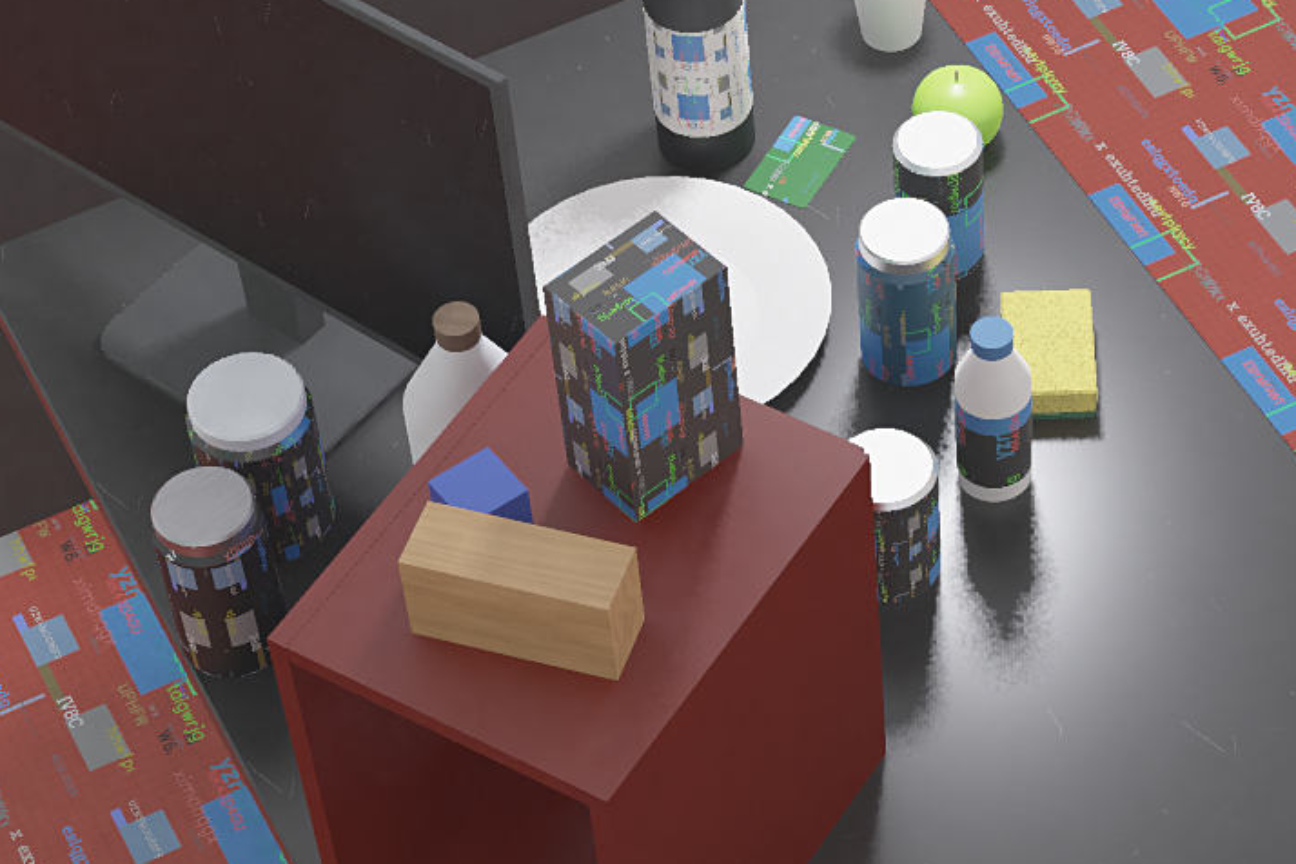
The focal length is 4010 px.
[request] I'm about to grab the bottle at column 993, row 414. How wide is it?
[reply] 5 centimeters or so.
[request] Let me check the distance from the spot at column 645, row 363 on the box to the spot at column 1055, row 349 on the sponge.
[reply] My estimate is 61 centimeters.
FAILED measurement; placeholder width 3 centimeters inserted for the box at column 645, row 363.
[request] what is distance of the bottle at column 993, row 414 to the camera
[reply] About 279 centimeters.
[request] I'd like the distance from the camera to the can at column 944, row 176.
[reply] Roughly 291 centimeters.
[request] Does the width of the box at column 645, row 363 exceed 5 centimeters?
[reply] yes
